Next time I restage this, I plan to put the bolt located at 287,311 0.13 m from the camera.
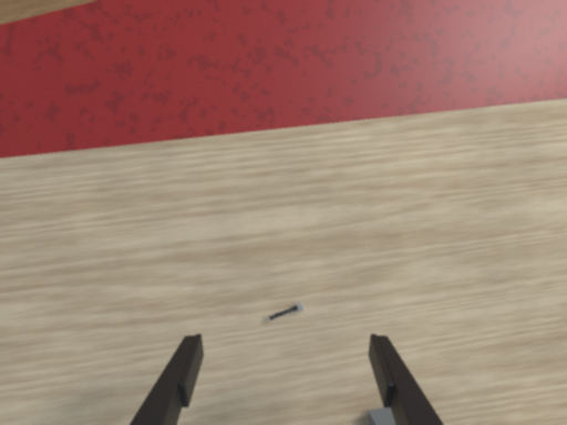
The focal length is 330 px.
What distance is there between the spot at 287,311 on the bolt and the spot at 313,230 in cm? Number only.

4.6

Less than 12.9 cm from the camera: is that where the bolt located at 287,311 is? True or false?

False.

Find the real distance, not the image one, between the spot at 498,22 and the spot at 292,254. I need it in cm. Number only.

18

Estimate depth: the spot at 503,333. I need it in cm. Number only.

19.1

